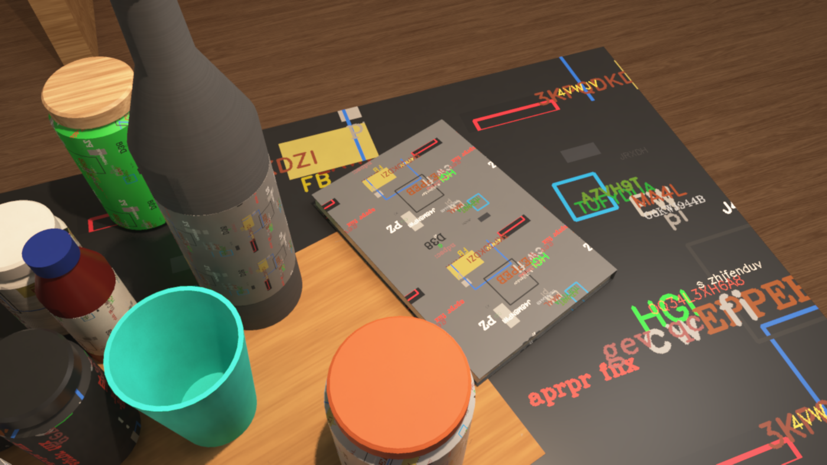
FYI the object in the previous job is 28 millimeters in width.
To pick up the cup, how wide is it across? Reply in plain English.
roughly 106 millimeters

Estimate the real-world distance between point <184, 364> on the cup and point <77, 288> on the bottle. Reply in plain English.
My estimate is 90 millimeters.

